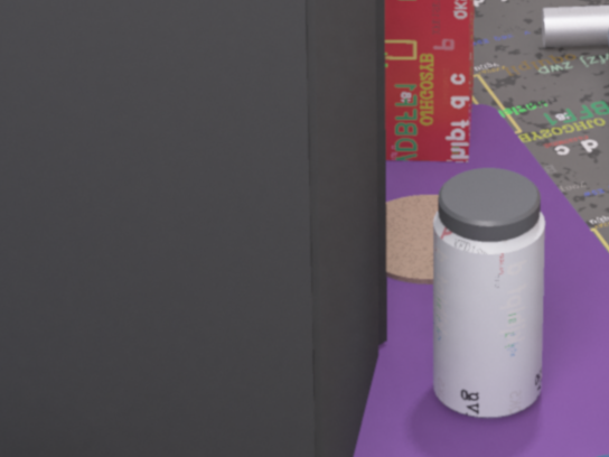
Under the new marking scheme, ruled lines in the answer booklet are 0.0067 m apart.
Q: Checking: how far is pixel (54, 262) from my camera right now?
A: 2.21 m
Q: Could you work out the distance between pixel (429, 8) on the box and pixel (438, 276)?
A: 0.27 m
